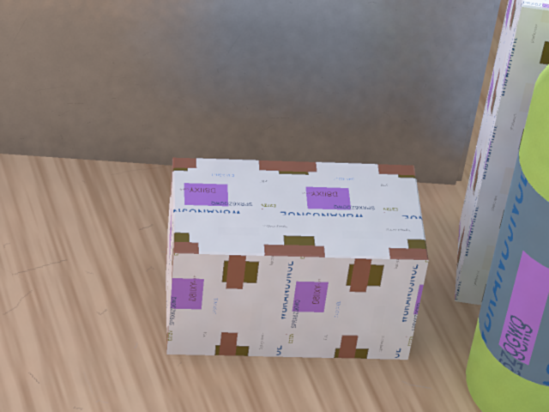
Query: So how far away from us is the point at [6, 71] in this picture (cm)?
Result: approx. 97.5 cm
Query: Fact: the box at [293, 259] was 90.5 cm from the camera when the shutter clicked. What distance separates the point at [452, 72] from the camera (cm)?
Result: approx. 100.6 cm
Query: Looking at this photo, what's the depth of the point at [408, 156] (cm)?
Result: approx. 105 cm
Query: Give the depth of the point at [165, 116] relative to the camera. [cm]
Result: approx. 102.9 cm
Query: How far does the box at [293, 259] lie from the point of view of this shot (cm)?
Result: 90.5 cm
